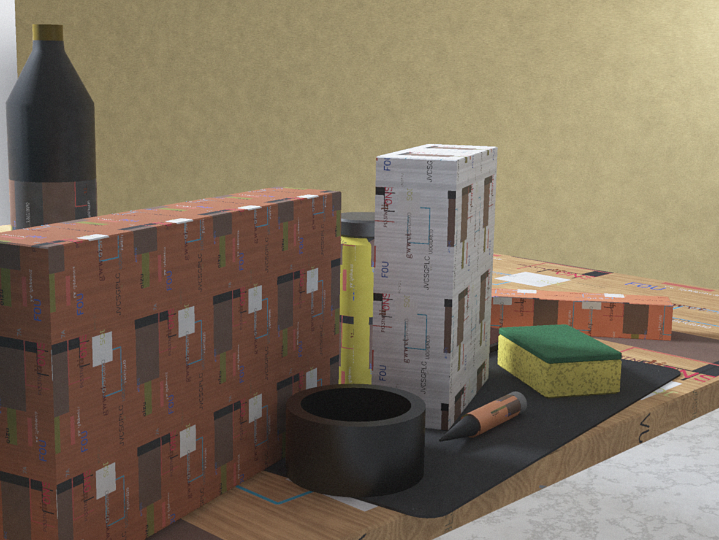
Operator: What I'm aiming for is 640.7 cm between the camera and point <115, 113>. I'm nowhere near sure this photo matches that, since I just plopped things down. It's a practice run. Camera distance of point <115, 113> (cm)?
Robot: Approx. 578.9 cm
